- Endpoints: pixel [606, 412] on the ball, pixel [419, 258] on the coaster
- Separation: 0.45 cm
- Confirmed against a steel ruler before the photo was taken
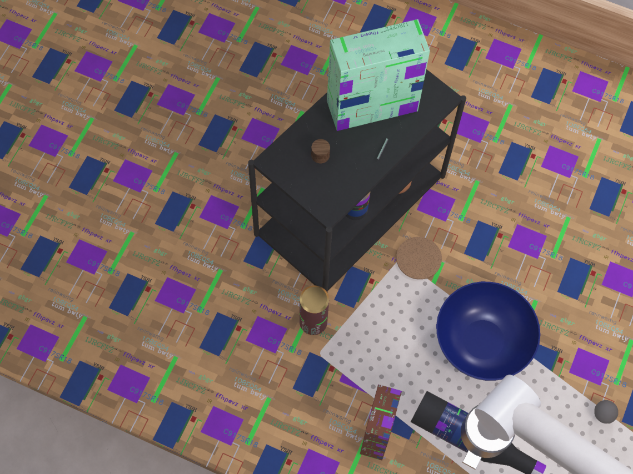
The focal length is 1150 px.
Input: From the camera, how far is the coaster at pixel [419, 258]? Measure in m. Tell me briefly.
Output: It's roughly 2.25 metres from the lens.
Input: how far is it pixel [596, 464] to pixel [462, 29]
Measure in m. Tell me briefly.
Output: Estimated: 1.15 metres.
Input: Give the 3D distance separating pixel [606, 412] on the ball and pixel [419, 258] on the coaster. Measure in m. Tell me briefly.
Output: About 0.45 metres, going by the photo. Is 0.45 cm a typo?
